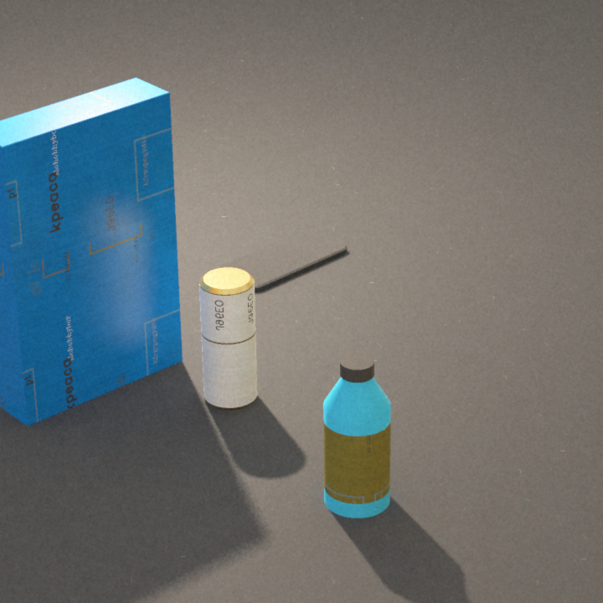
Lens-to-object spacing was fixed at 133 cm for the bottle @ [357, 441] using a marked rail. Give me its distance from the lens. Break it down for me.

Depth ≈ 133.0 cm (from the question)
There's nothing to calculate: the depth is 133.0 cm.
